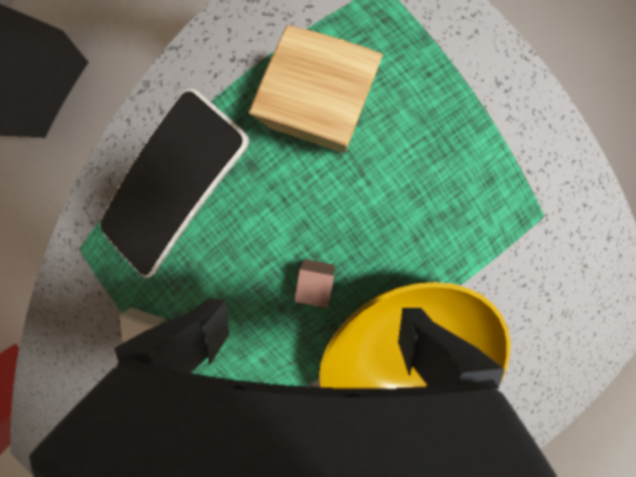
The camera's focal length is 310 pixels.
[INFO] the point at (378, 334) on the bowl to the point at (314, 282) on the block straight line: 7.2cm
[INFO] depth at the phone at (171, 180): 21cm
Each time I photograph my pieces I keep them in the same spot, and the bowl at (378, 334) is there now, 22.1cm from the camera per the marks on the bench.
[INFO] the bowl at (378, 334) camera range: 22.1cm
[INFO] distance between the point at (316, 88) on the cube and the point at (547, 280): 23.3cm
